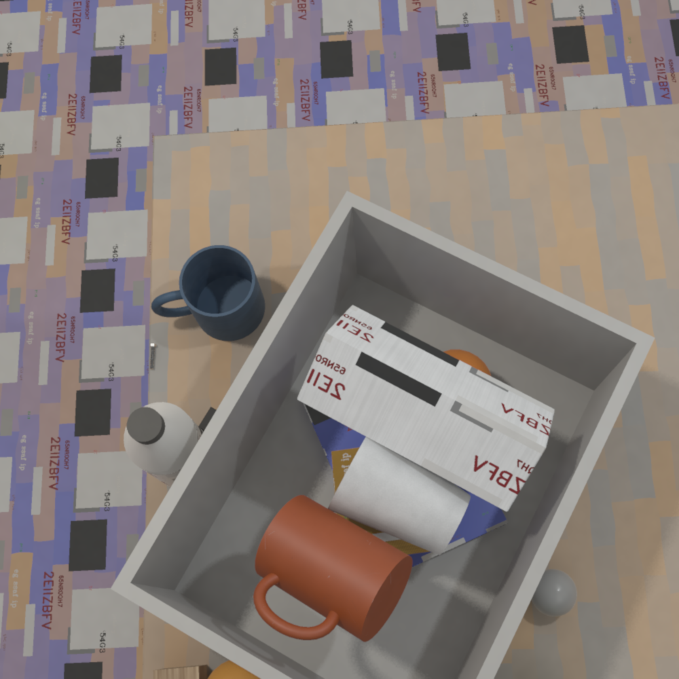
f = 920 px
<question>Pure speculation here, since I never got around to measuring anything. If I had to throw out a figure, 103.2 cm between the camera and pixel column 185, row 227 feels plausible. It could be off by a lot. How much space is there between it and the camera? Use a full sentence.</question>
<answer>The range from the camera to pixel column 185, row 227 is 102.7 cm.</answer>
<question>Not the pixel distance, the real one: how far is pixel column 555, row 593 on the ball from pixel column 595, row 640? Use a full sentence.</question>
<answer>The straight-line distance between pixel column 555, row 593 on the ball and pixel column 595, row 640 is 7.4 cm.</answer>
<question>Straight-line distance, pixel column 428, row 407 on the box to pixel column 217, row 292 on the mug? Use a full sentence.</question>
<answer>The vector from pixel column 428, row 407 on the box to pixel column 217, row 292 on the mug has a length of 34.2 cm.</answer>
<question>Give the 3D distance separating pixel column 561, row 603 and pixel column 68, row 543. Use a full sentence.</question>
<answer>Measured in 3D, the distance from pixel column 561, row 603 to pixel column 68, row 543 is 124.7 cm.</answer>
